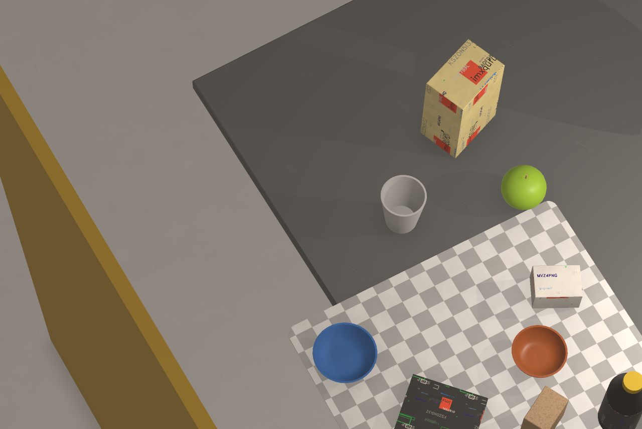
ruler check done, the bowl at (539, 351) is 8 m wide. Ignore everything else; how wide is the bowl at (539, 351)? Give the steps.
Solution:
8 m can't be right, so I'll go by the picture.
Distance ≈ 296.7 cm
Edges: (511, 351), (567, 351)
Size in the image = 567 − 511 = 56 px
Focal length ≈ 1940 px
Physical size = distance × size in the image ÷ focal length = 296.7 × 56 ÷ 1940 = 8.6 cm
